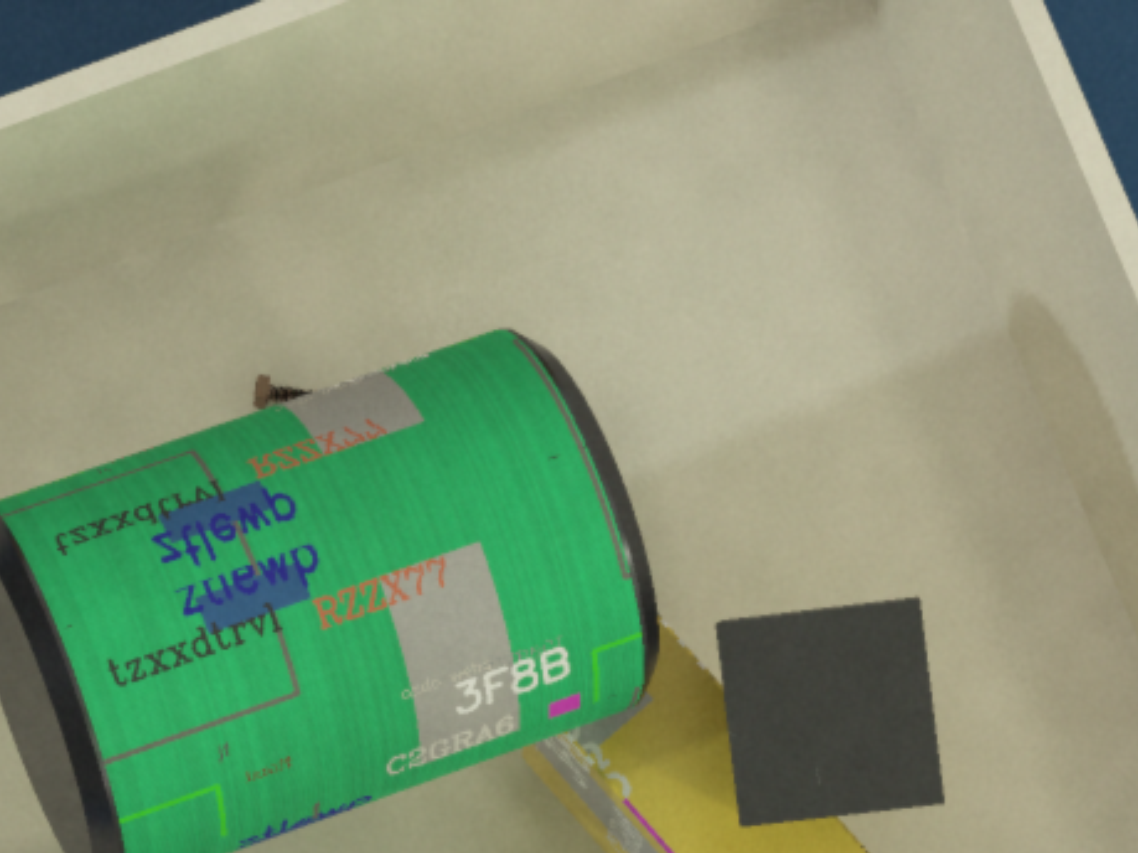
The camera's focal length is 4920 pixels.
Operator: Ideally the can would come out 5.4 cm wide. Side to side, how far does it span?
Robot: 7.3 cm
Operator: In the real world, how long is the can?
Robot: 12.4 cm
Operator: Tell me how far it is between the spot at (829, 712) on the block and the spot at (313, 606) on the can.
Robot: 9.9 cm
